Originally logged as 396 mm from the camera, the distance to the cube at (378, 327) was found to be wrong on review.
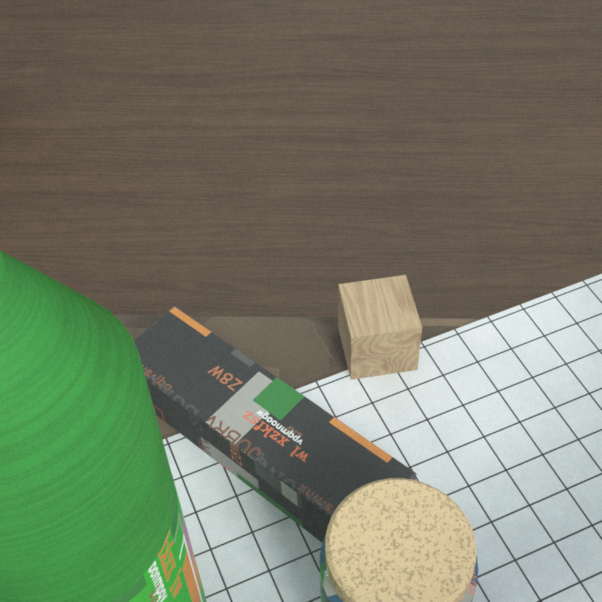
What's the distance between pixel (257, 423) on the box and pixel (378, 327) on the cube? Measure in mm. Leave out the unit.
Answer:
94
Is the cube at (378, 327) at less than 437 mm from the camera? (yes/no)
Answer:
No.
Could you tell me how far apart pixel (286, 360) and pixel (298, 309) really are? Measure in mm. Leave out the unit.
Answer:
1144
